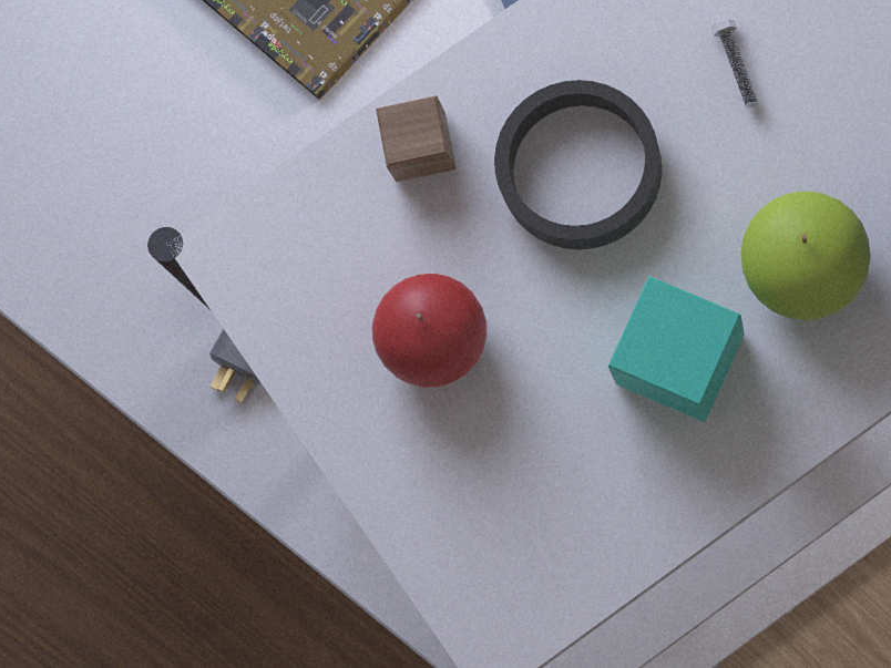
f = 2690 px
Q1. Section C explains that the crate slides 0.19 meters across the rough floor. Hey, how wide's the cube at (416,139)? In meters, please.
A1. 0.04 meters

